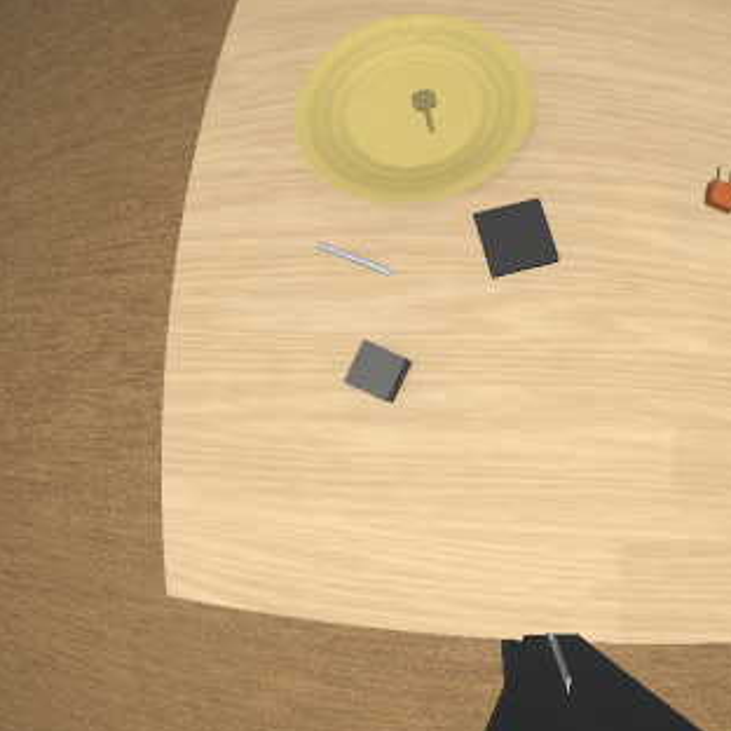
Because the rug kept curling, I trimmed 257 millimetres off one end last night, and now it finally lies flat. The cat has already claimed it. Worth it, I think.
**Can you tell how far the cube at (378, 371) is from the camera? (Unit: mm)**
Around 404 millimetres.

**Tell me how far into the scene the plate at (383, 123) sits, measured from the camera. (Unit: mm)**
Around 456 millimetres.

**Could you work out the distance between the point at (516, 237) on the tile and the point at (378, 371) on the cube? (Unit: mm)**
Around 156 millimetres.

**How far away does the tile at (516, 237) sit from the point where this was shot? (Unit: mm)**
Around 417 millimetres.

